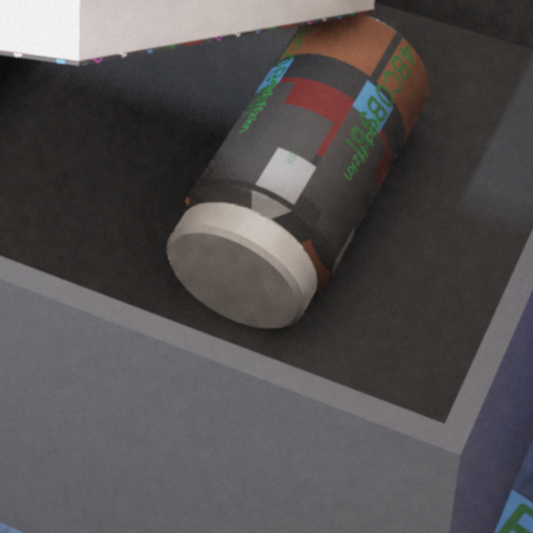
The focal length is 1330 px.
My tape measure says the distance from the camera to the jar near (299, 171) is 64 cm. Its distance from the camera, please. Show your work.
Depth: about 64.0 cm (your figure)
Answer: 64.0 cm
